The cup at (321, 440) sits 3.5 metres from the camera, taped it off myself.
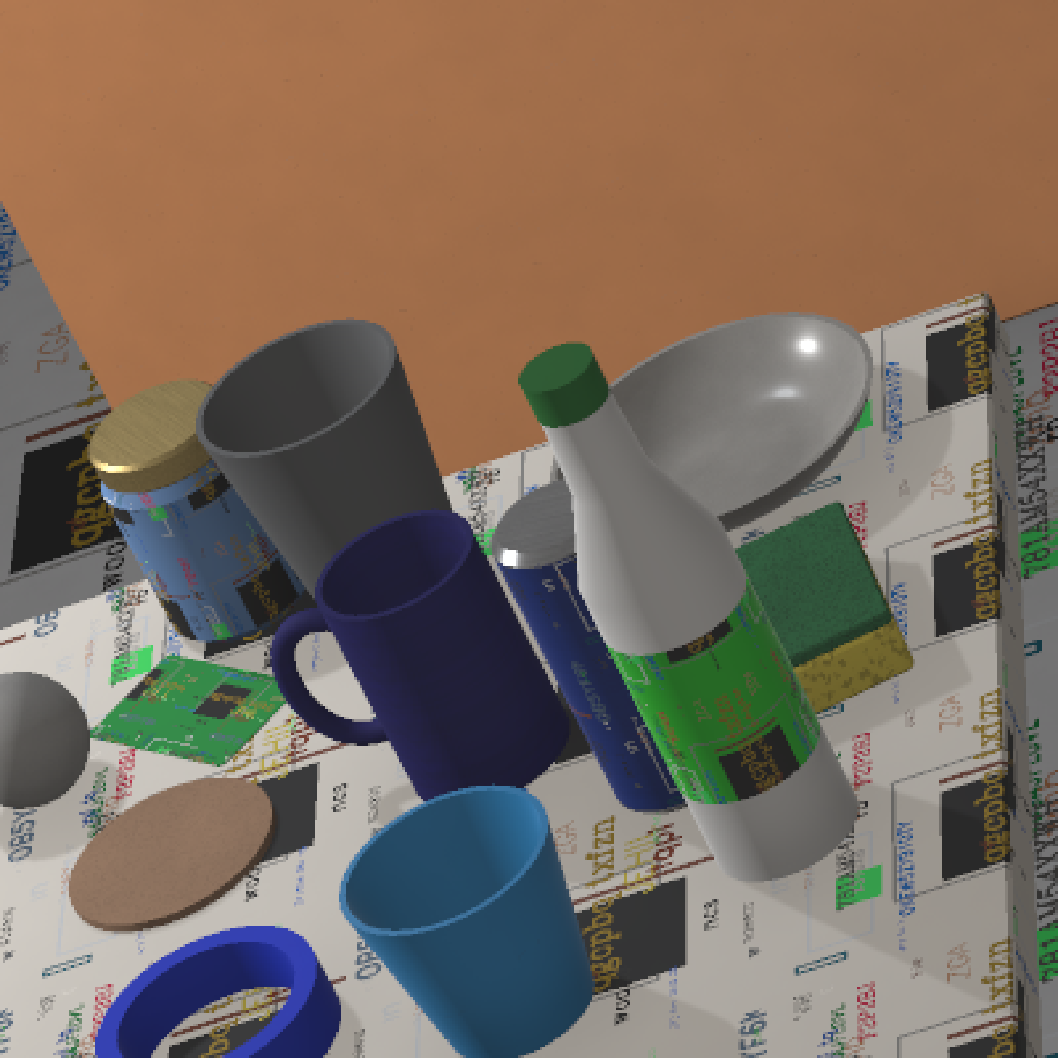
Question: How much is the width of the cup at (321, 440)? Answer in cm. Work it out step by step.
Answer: Distance = 350.0 cm (your figure)
Opposite edges: (243, 499), (410, 393)
Apparent size = √((410 − 243)² + (499 − 393)²) = 198 px
Focal length ≈ 8710 px
Physical size = distance × apparent size ÷ focal length = 350.0 × 198 ÷ 8710 = 8.0 cm
